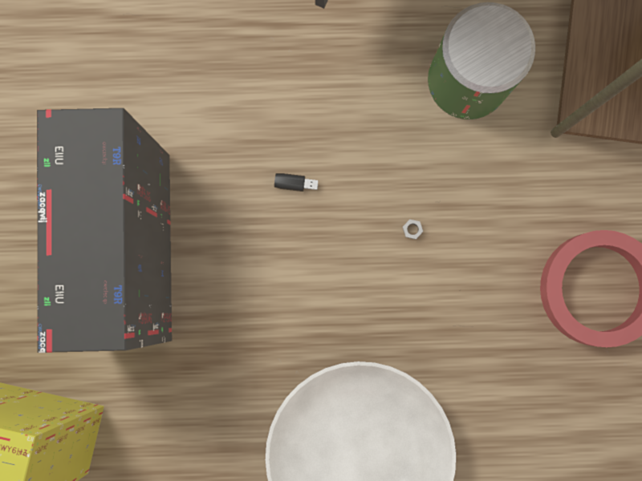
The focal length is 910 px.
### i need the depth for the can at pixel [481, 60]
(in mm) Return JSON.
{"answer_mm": 720}

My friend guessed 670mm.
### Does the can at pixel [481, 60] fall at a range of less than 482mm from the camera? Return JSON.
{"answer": false}

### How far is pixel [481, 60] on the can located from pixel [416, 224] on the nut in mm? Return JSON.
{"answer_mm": 164}

